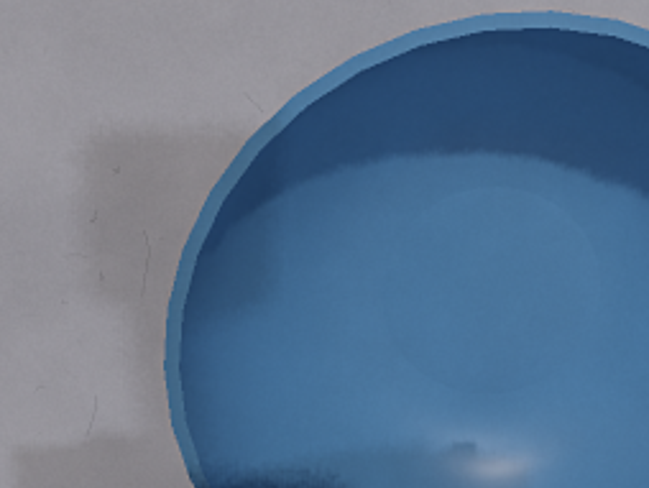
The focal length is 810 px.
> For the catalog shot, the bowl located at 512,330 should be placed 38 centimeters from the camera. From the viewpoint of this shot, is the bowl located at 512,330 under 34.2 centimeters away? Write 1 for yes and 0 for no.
1
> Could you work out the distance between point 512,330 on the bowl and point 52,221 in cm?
Roughly 12 centimeters
